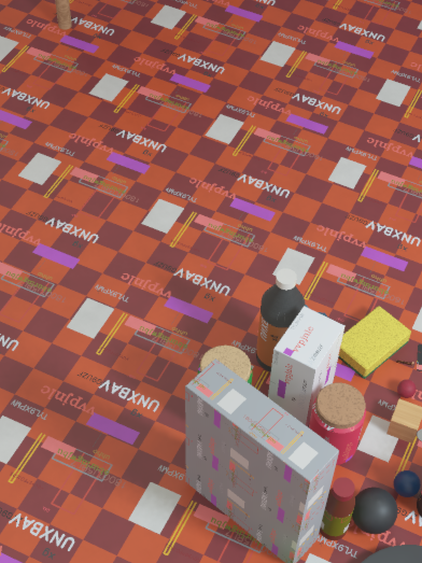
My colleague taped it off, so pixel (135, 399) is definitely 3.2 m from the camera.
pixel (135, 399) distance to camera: 3.2 m
